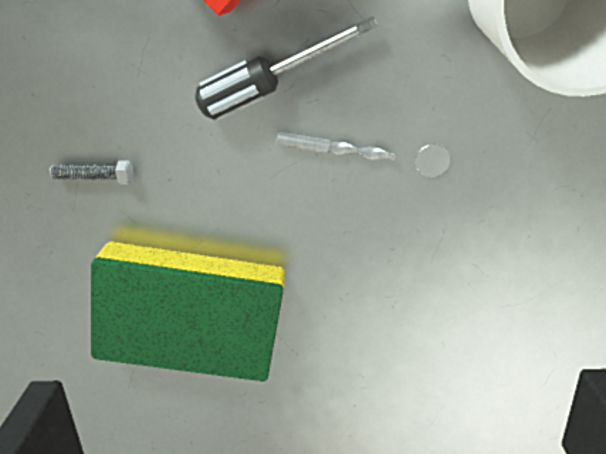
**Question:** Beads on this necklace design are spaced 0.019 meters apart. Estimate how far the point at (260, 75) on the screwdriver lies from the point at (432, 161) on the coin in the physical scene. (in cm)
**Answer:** It's about 10.9 cm.

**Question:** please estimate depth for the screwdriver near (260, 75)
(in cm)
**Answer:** 25.3 cm.

